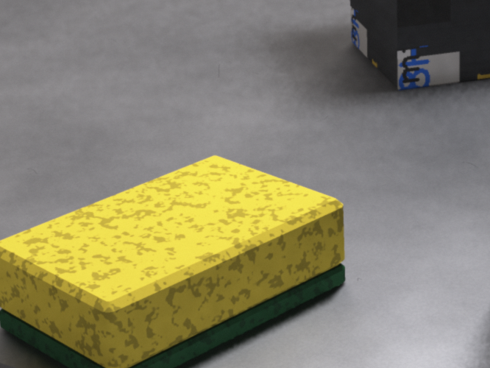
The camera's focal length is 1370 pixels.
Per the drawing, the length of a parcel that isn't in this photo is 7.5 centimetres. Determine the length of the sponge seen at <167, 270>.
The longest visible dimension of the sponge seen at <167, 270> is 9.9 centimetres.
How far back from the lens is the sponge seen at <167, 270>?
Seen from the camera, the sponge seen at <167, 270> lies at a depth of 35.7 centimetres.
